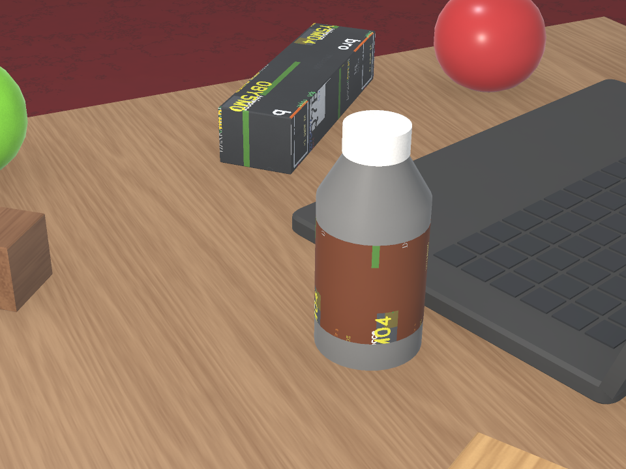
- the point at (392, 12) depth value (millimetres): 3603
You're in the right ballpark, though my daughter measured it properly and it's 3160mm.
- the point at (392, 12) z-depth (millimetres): 3160
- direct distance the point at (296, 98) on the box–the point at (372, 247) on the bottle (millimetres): 206
